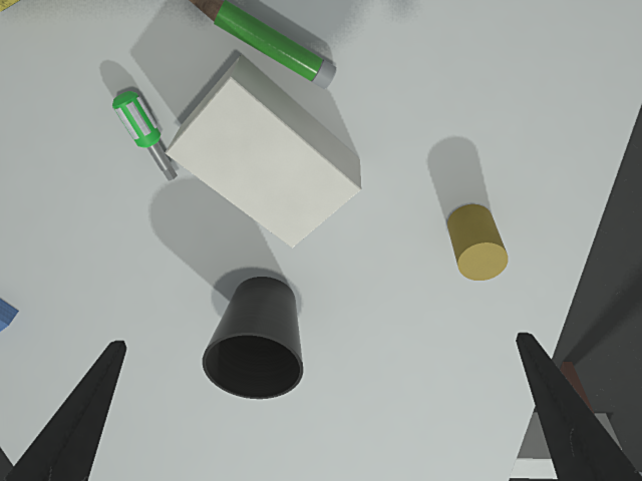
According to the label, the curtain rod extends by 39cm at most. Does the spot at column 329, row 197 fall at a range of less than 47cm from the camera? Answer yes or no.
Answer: Yes.
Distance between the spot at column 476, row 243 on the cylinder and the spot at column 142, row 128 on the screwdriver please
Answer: 26.4cm.
